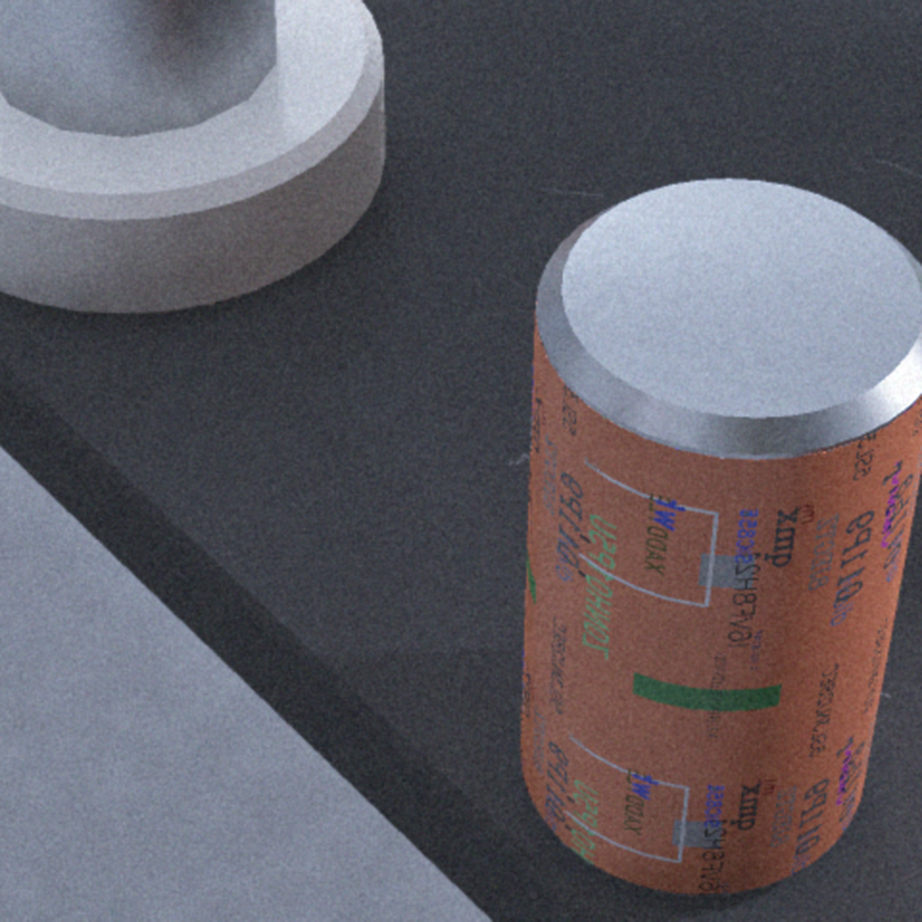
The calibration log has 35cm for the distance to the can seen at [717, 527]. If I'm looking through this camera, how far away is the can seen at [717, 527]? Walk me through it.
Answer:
Depth ~ 35.0 cm (given)
Answer: 35.0 cm
